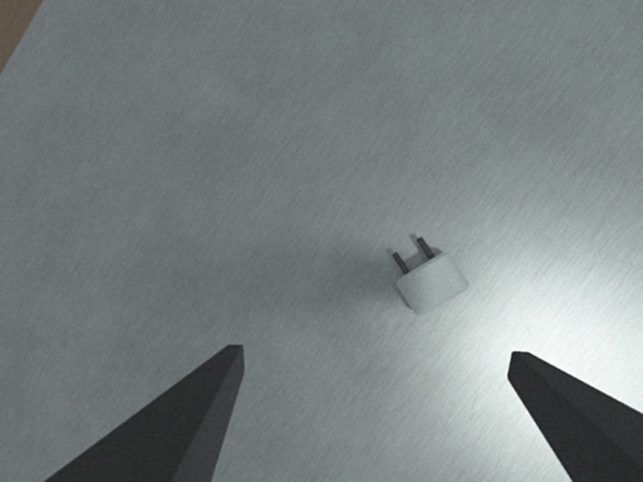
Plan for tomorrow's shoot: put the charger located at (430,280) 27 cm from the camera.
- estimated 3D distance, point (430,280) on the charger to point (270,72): 21 cm
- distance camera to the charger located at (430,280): 21 cm
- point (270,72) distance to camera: 28 cm
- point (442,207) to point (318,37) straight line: 17 cm
